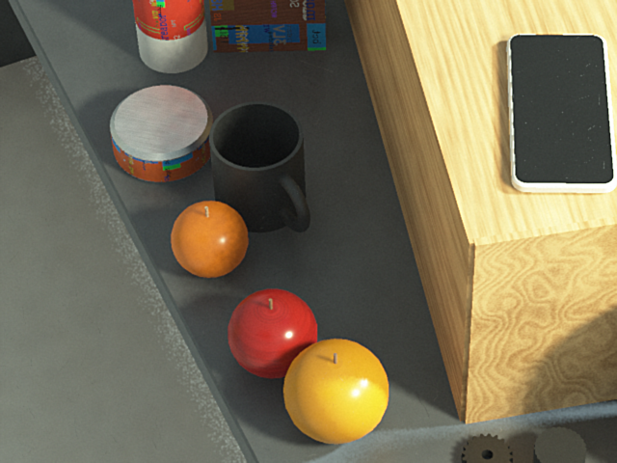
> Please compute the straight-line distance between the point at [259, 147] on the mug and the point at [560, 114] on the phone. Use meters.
0.33 m
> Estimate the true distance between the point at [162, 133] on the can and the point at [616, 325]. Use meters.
0.43 m
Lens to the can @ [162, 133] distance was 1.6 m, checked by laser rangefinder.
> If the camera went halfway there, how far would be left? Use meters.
0.8 m
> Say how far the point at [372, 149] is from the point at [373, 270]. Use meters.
0.13 m
